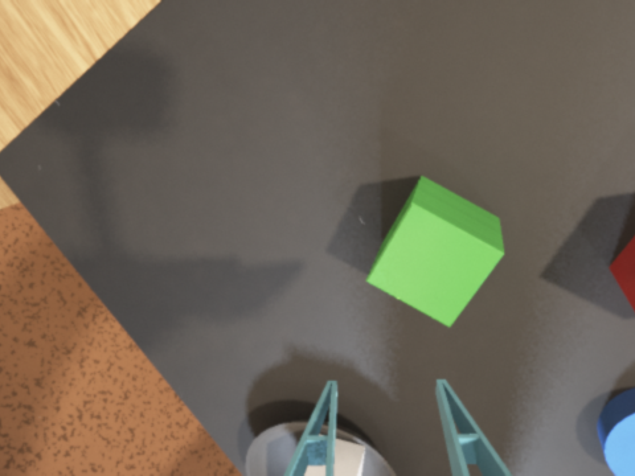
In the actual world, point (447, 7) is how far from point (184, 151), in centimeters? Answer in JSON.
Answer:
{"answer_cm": 18}
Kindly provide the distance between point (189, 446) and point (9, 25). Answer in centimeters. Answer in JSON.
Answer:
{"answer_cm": 122}
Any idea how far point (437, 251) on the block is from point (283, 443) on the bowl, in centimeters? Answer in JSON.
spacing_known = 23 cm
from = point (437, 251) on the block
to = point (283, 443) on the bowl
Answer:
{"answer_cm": 23}
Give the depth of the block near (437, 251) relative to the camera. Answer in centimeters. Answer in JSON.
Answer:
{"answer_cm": 22}
